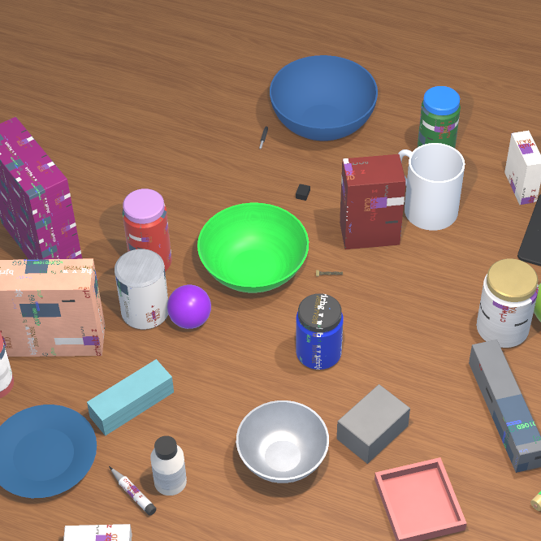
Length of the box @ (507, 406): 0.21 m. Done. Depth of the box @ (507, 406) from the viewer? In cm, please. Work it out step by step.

Actual size ≈ 21.0 cm, as given
Endpoints: (480, 343), (534, 468)
Size in pixels = √((534 − 480)² + (468 − 343)²) = 136 px
Focal length ≈ 1290 px
Distance from the camera = focal length × actual size / size in pixels = 1290 × 21.0 / 136 = 199.2 cm
